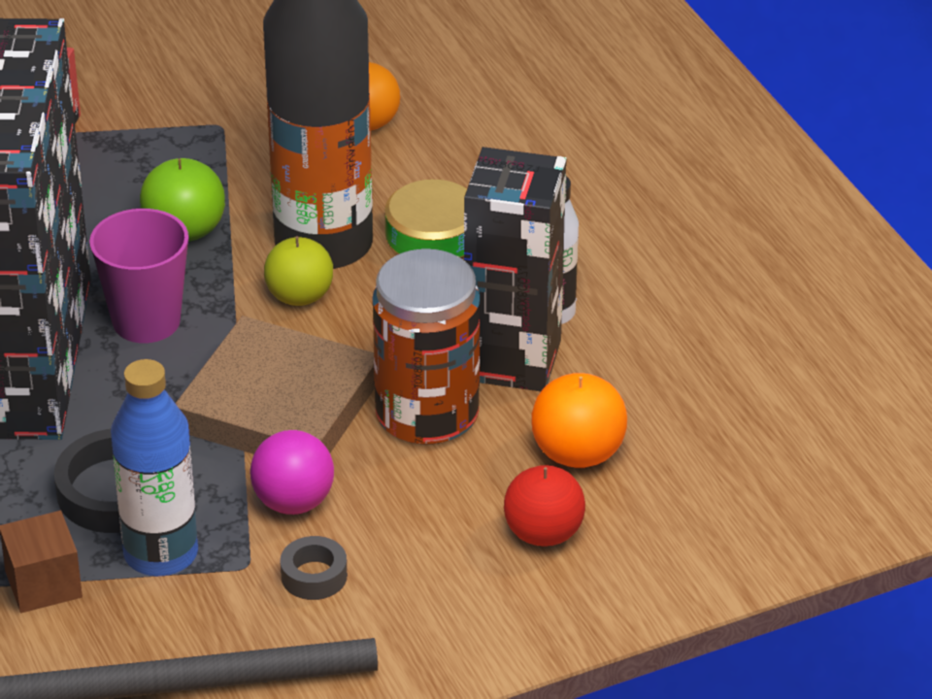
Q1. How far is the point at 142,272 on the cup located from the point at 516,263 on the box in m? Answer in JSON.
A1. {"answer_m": 0.32}

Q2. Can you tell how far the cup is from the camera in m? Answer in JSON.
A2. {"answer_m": 2.47}

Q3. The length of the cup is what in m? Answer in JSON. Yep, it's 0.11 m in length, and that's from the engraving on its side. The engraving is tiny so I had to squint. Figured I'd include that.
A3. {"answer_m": 0.11}

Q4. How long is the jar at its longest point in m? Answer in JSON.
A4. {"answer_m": 0.16}

